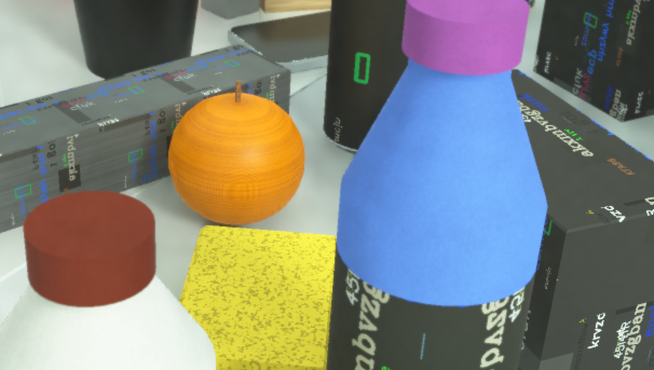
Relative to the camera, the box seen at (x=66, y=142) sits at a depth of 0.48 metres.
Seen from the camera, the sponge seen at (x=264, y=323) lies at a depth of 0.39 metres.
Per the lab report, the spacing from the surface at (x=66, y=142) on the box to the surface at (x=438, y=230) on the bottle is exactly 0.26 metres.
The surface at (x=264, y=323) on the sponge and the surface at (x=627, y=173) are 0.14 metres apart.
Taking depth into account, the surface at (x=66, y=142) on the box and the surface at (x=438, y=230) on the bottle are 0.26 metres apart.
